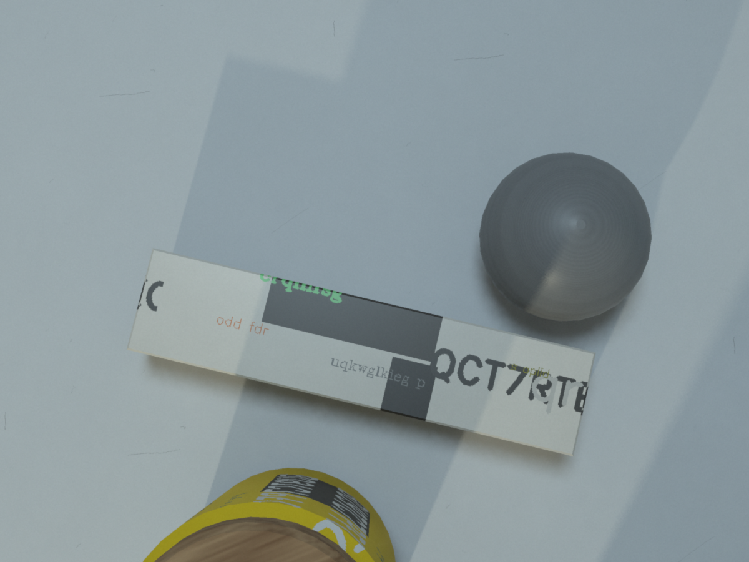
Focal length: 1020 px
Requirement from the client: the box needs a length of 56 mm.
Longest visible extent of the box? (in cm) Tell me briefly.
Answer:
Maybe 17.8 centimeters.
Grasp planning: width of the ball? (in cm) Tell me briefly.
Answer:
6.4 centimeters wide.
